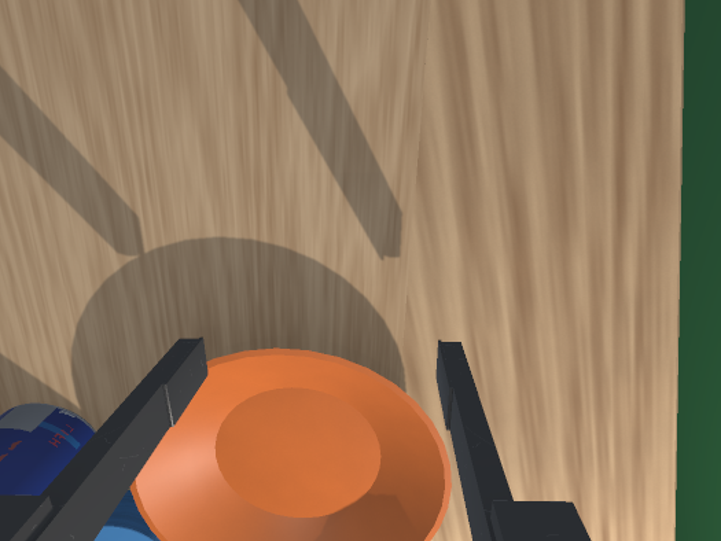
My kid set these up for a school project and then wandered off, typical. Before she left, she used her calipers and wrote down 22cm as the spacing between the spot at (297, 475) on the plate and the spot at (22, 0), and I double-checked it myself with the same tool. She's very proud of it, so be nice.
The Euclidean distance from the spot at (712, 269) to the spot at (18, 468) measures 62.6cm.
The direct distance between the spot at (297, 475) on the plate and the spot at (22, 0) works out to 22cm.
